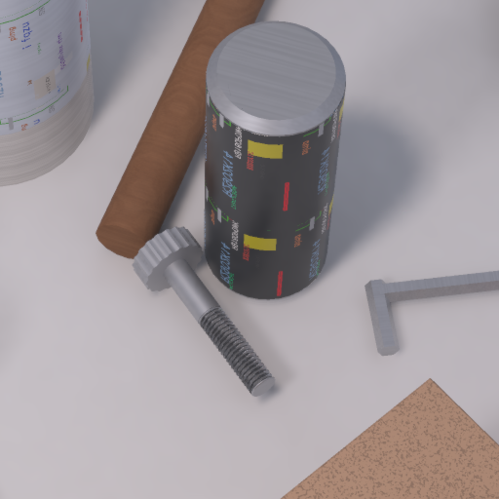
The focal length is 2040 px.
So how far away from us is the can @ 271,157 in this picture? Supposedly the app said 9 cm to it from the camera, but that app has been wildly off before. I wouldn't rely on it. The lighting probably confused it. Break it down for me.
True size ≈ 5.2 cm
Edges: (204, 159), (336, 161)
Size in pixels = √((336 − 204)² + (161 − 159)²) = 132 px
Depth = focal length × true size ÷ size in pixels = 2040 × 5.2 ÷ 132 = 80.4 cm
